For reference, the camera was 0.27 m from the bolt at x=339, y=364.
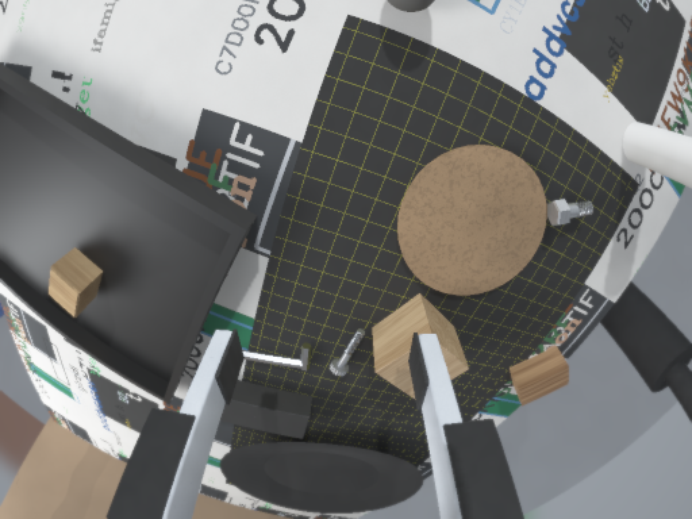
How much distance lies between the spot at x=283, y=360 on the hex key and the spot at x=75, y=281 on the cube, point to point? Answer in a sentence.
I get 0.205 m.
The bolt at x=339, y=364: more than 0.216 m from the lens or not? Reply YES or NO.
YES.
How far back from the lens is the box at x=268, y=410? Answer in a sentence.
That's 0.282 m.
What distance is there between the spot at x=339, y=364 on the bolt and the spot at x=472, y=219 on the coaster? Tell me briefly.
0.163 m
